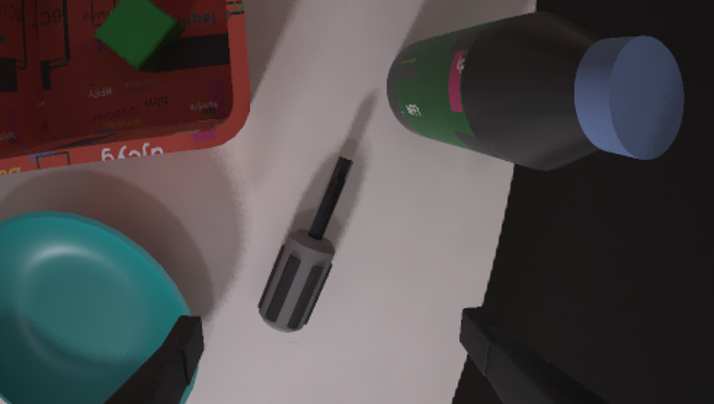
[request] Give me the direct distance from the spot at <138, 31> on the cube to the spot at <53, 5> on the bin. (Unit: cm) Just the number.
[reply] 6.2
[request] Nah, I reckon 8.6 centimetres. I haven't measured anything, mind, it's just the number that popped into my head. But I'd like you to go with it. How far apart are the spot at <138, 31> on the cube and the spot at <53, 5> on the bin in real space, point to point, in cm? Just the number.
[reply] 6.2
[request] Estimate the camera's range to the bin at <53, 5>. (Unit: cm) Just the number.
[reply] 17.3
